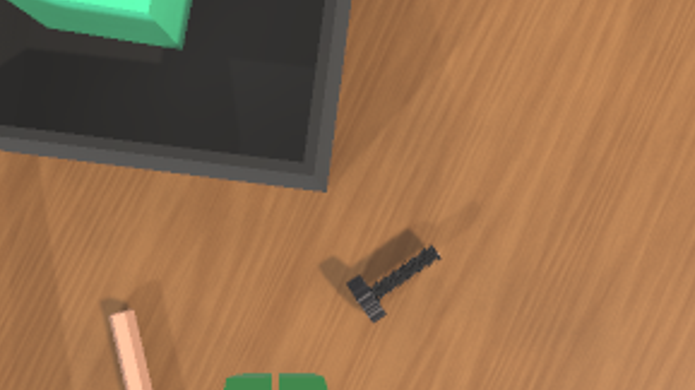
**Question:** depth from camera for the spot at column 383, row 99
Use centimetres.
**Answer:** ~24.3 cm

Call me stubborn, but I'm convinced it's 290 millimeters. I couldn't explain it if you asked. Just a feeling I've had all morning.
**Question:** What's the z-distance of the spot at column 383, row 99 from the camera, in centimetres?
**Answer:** ~24.3 cm

